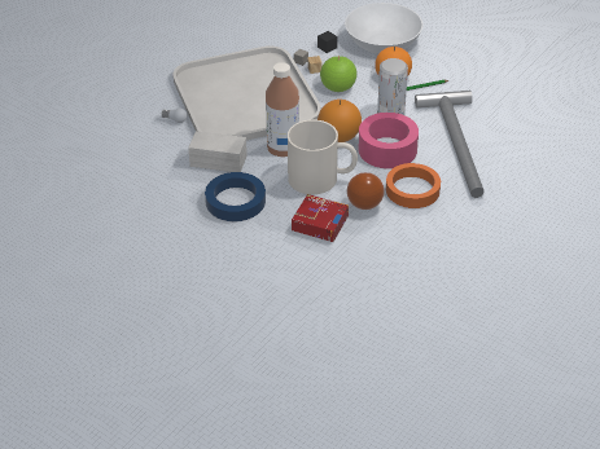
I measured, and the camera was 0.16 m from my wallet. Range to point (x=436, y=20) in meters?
2.5 m
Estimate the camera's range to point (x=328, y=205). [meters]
2.01 m
